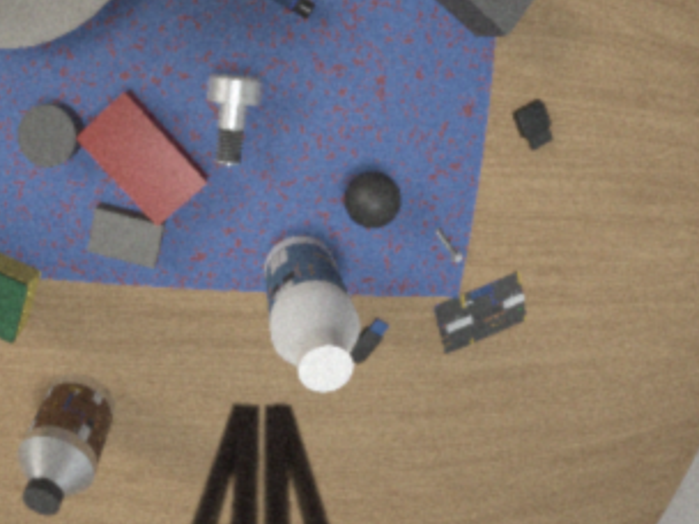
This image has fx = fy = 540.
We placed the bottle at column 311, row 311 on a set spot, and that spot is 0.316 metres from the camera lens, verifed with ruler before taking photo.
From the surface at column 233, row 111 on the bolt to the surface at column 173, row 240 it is 0.117 metres.
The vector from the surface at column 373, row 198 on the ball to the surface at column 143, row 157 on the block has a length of 0.163 metres.
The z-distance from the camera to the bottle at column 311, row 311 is 0.316 metres.
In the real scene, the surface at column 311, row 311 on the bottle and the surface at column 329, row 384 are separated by 0.045 metres, point to point.
